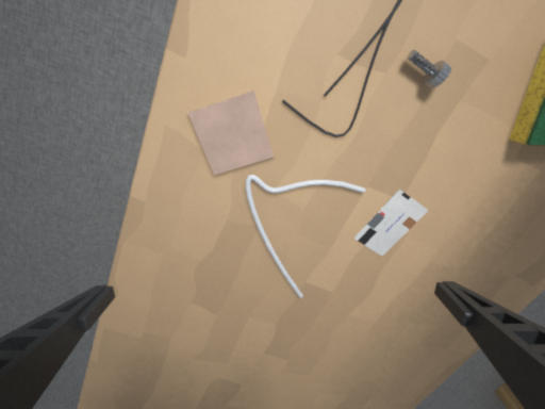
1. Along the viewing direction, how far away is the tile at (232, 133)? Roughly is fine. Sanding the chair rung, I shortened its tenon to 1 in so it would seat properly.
About 12 in.
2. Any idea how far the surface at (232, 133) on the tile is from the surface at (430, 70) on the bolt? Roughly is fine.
Estimated: 8 in.
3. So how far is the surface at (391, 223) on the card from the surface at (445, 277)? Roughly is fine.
5 in
